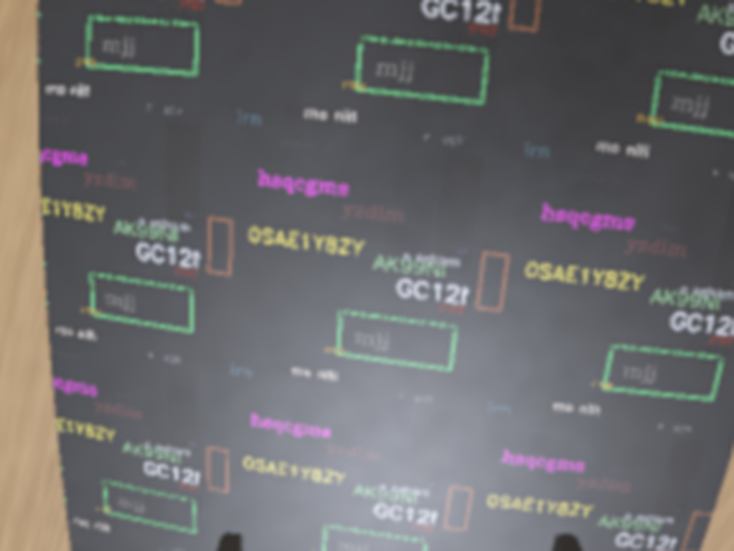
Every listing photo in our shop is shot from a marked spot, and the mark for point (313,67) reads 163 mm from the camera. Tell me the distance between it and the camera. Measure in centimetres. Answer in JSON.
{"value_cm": 16.3}

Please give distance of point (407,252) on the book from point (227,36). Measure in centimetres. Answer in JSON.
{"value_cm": 5.4}

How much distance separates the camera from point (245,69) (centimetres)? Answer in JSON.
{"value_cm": 16.5}

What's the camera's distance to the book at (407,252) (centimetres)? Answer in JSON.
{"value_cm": 17.4}

